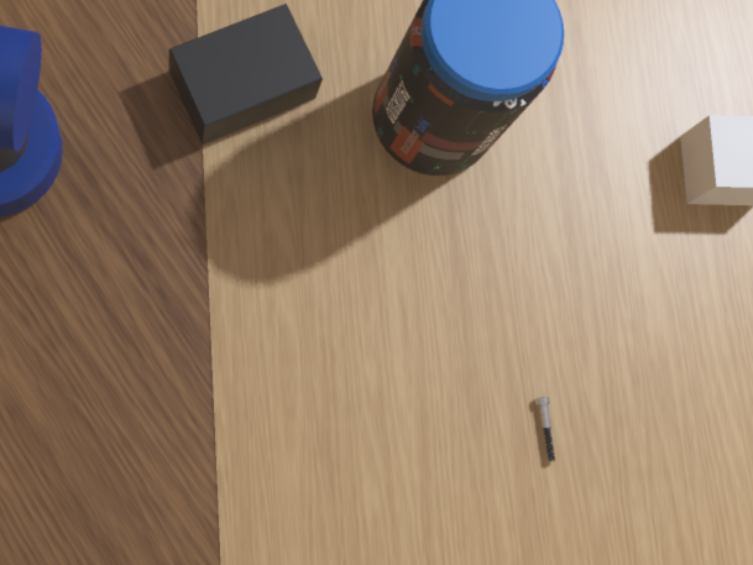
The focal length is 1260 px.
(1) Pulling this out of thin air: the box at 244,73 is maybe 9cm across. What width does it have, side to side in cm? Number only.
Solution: 7.5
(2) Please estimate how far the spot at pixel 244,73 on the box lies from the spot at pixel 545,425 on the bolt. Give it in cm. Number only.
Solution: 25.1
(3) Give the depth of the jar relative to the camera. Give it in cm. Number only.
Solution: 58.3
